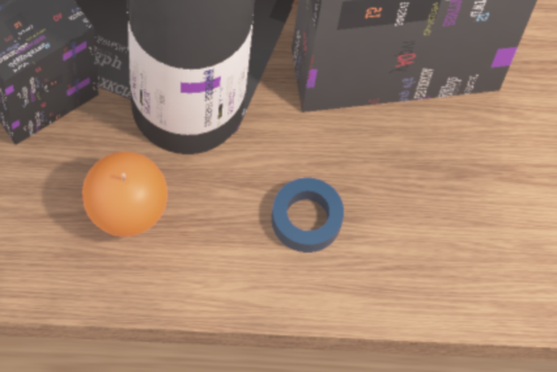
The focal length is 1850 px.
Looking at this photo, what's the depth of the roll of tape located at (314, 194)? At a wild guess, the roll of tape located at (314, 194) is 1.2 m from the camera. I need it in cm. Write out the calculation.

Physical size ≈ 5.3 cm
Edges: (272, 215), (343, 215)
Apparent size = 343 - 272 = 71 px
Distance from the camera = focal length * physical size / apparent size = 1850 * 5.3 / 71 = 138.1 cm
